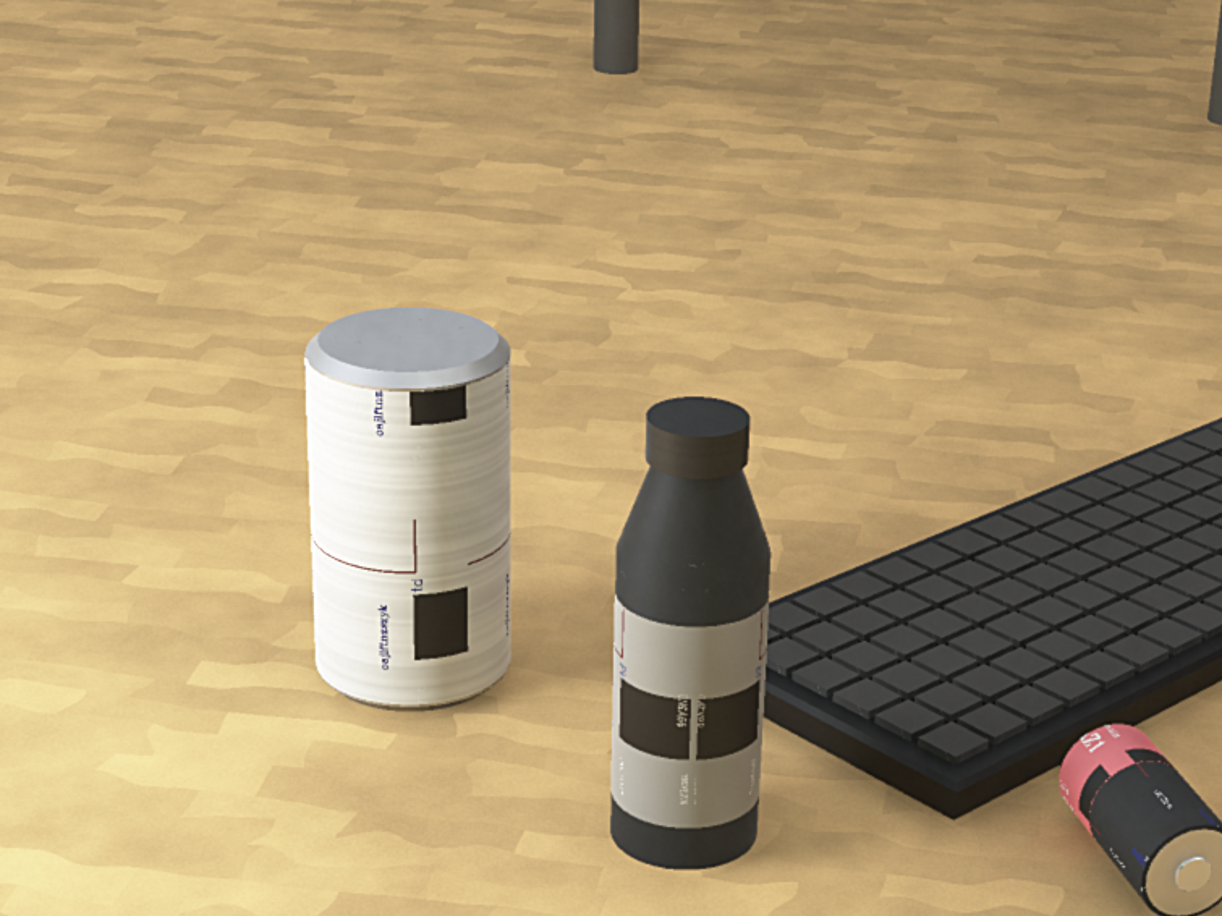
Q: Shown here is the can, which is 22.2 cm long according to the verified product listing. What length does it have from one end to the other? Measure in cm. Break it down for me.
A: Real size = 22.2 cm (given)
No estimate is needed, so the answer is 22.2 cm.
